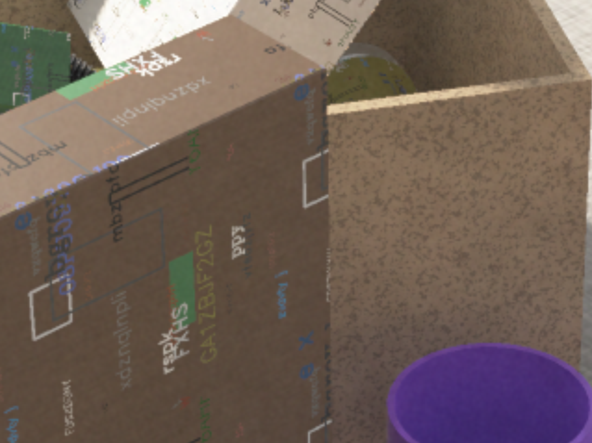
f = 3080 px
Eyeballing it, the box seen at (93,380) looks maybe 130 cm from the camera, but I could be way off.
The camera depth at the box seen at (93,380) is 116 cm.
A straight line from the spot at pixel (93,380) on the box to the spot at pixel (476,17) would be 39.8 cm long.
